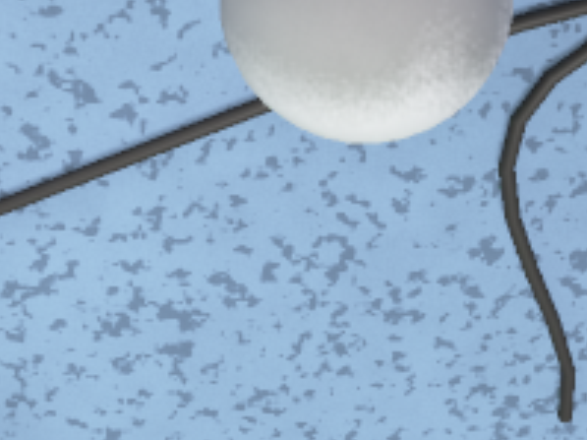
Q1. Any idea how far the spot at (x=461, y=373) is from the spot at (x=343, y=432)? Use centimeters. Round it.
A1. 3

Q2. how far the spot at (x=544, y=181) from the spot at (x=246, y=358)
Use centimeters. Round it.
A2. 7

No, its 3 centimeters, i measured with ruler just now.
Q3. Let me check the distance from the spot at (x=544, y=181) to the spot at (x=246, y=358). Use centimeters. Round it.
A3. 3

